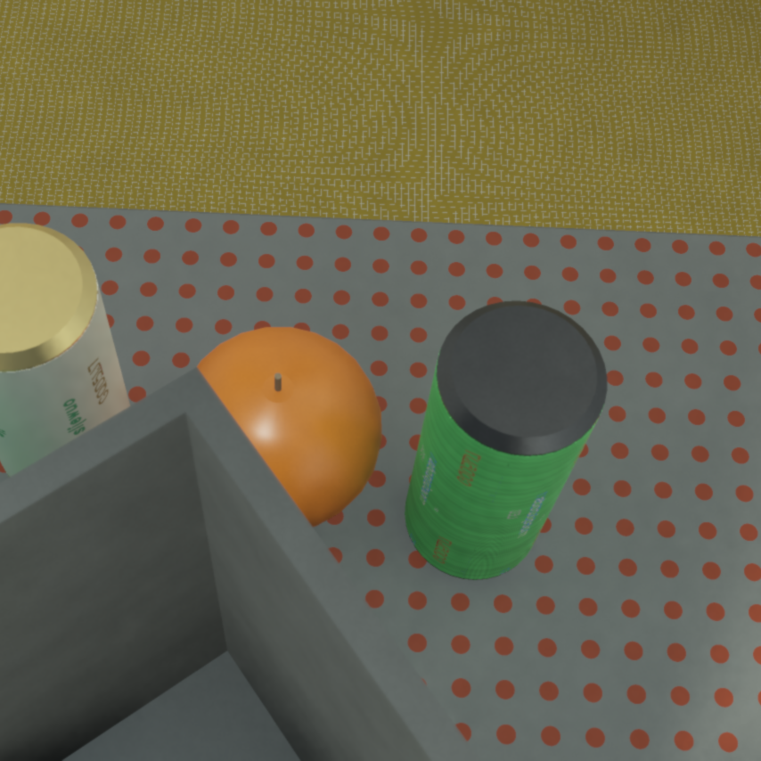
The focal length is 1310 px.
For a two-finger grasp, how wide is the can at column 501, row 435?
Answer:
2 in
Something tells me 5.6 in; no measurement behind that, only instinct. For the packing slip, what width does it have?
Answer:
2 in
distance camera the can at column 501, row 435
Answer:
15.5 in
